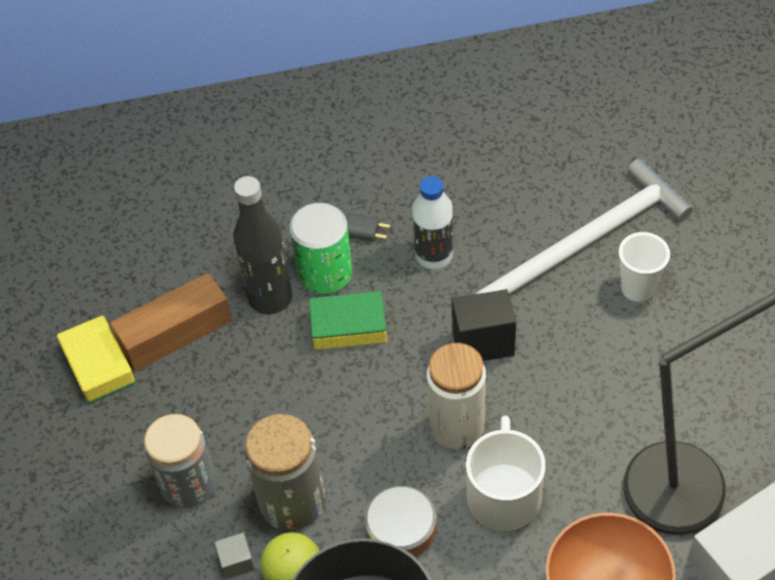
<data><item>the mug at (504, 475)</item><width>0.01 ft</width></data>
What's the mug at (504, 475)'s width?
About 0.3 ft, going by the photo. Is 0.01 ft a typo?

